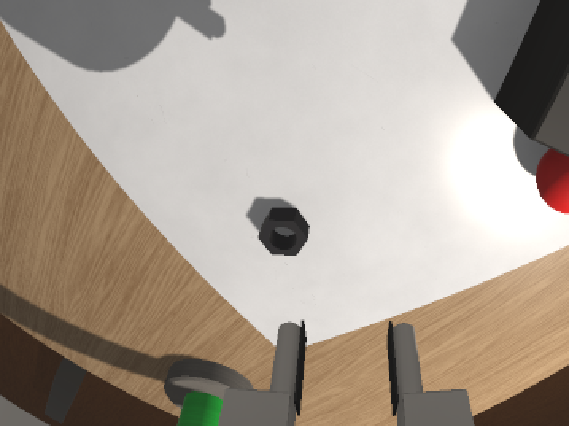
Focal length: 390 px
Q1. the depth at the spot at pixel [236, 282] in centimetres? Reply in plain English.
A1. The z-distance from the camera to the spot at pixel [236, 282] is 27.2 centimeters.

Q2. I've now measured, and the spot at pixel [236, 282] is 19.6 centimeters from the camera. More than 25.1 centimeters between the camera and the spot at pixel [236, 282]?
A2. Nope

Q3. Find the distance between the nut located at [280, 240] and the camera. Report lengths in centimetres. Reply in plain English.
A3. In camera coordinates, the nut located at [280, 240] has a depth of 17.1 centimeters.

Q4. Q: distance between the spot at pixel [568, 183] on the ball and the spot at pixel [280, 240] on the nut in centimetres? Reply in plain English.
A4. Measured in 3D, the distance from the spot at pixel [568, 183] on the ball to the spot at pixel [280, 240] on the nut is 12 centimeters.

